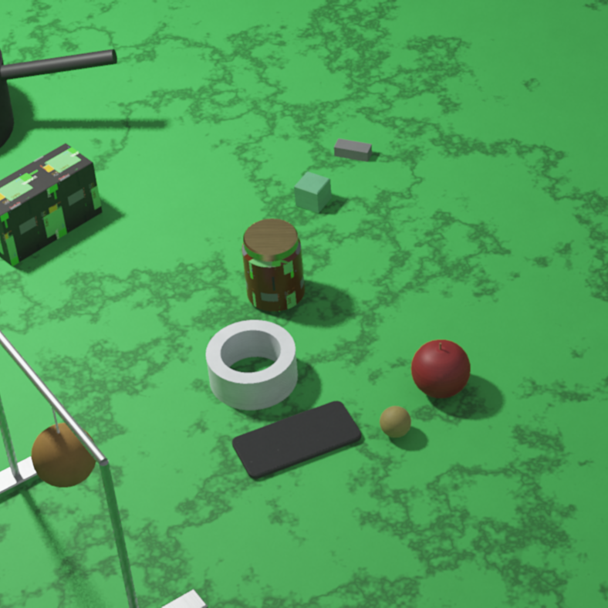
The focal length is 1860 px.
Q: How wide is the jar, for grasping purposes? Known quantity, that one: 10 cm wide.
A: 10 cm
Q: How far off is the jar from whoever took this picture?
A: 316 cm
